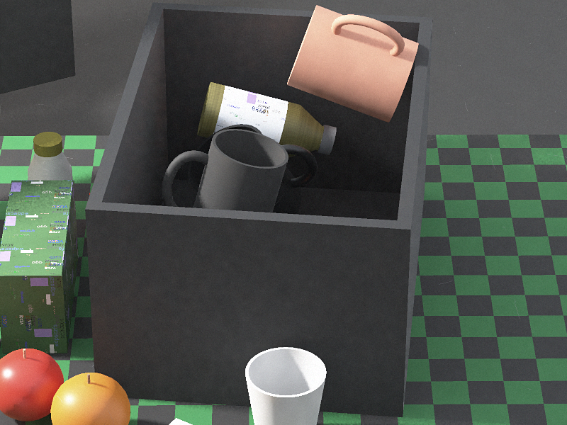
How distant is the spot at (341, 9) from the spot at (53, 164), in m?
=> 2.45 m
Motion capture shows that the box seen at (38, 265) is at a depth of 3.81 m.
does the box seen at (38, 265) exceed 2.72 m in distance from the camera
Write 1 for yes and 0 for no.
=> 1
